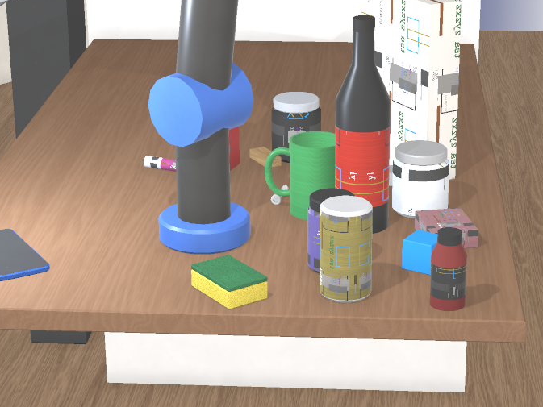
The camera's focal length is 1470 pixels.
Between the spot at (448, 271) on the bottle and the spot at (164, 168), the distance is 0.66 meters.
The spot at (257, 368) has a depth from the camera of 3.34 meters.
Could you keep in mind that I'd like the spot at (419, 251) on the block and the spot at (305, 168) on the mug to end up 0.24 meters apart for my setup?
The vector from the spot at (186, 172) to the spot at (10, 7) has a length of 1.44 meters.
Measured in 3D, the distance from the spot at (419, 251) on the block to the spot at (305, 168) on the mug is 0.25 meters.
